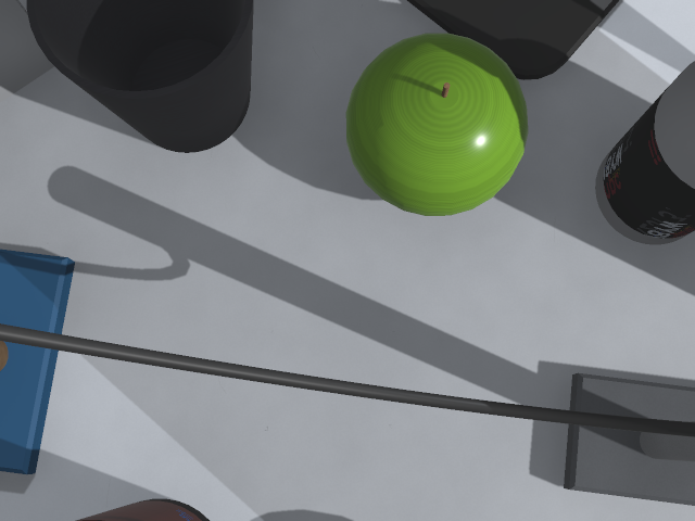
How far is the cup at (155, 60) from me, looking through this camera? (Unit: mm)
456

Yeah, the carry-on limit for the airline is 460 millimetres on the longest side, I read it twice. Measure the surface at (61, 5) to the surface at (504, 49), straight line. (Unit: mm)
212

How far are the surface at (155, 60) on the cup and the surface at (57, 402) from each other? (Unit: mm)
176

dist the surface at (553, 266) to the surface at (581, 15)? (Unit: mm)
128

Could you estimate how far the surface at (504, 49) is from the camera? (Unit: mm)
450

